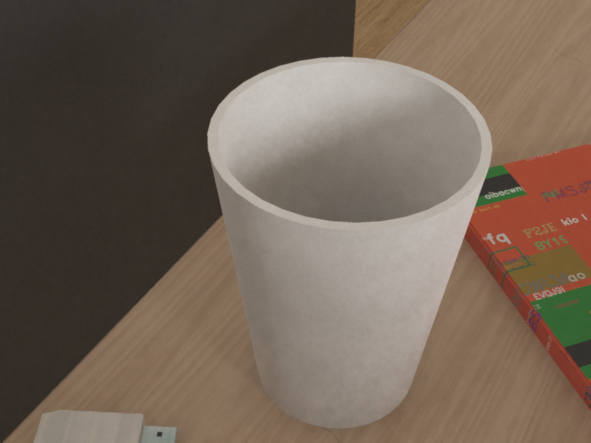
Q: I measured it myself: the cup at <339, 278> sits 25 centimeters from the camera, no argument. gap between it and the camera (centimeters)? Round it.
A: 25 centimeters
